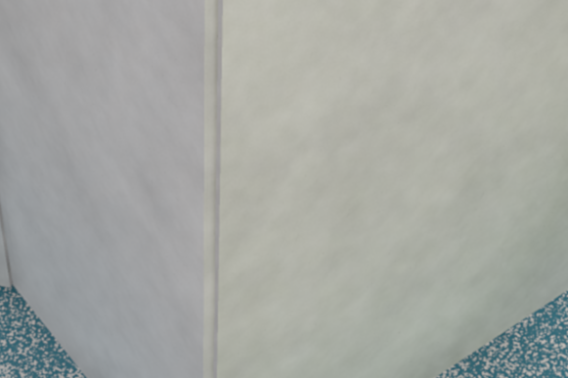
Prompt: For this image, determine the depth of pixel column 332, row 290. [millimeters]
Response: 1020 mm

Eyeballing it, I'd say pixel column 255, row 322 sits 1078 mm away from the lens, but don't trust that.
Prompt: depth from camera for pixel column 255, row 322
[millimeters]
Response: 984 mm

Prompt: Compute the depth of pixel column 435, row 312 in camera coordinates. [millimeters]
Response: 1145 mm

